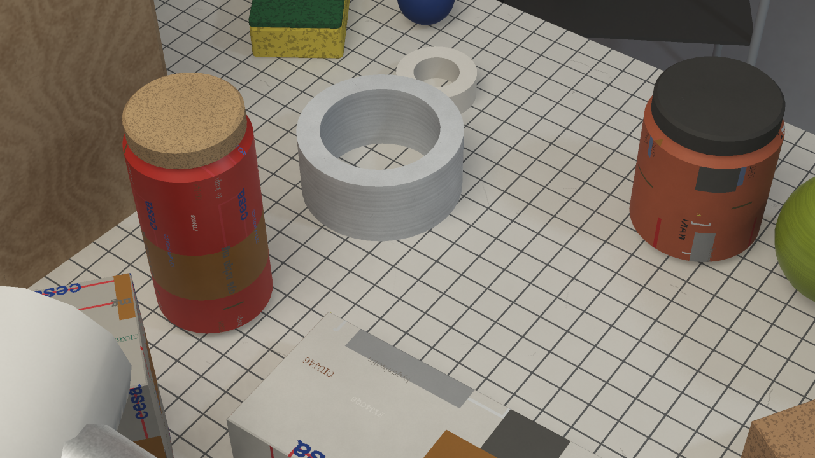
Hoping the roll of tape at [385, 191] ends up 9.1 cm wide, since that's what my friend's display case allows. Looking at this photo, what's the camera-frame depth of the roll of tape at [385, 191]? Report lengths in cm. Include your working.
True size ≈ 10.1 cm
Opposite edges: (298, 158), (462, 158)
Size in the image = 462 − 298 = 164 px
Focal length ≈ 1320 px
Depth = focal length × true size ÷ size in the image = 1320 × 10.1 ÷ 164 = 81.3 cm
